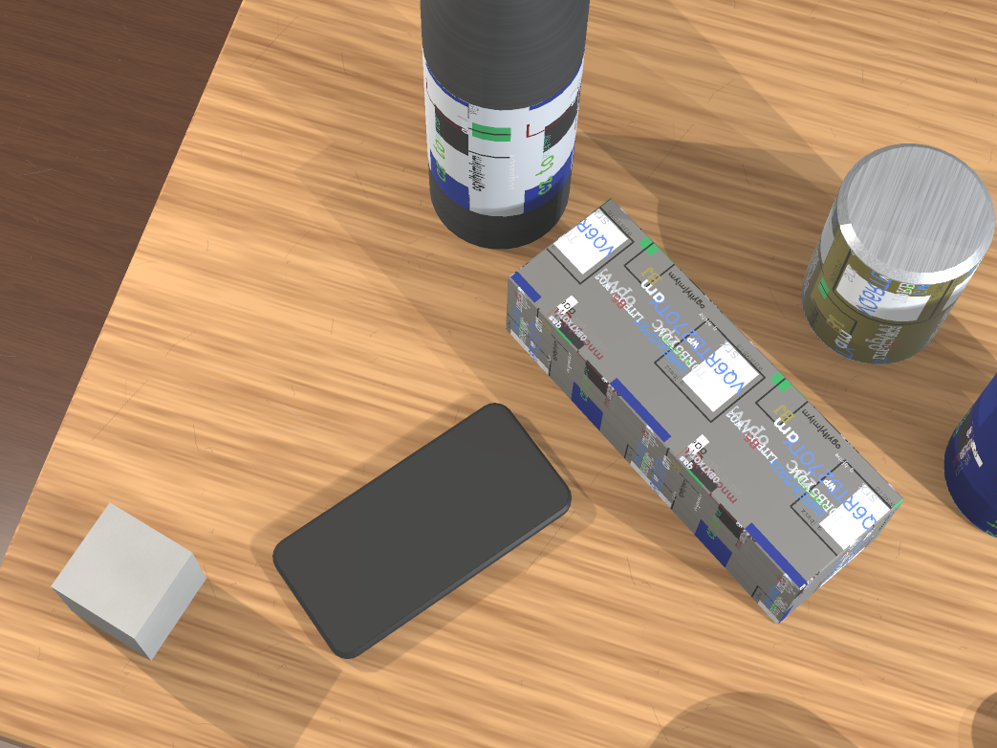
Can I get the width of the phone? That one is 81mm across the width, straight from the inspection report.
81mm
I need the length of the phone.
166mm
